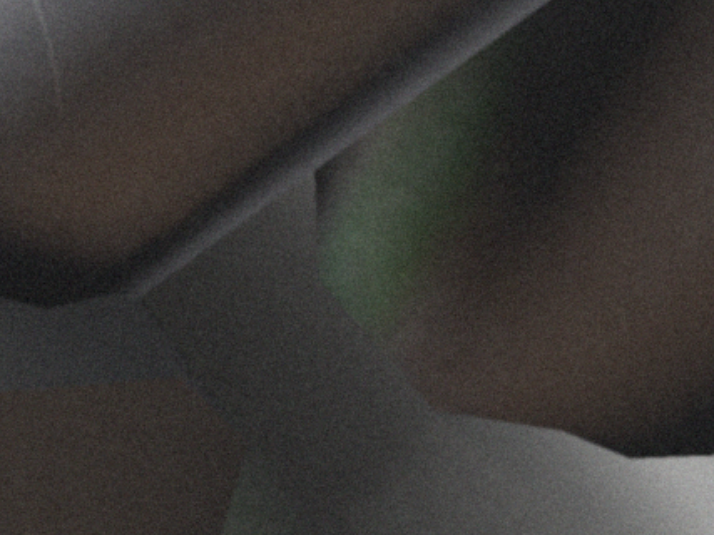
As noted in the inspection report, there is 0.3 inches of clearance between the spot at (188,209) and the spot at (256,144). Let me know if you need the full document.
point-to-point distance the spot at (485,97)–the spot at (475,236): 0.5 inches
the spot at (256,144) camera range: 9.3 inches
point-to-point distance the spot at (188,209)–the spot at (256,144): 0.3 inches
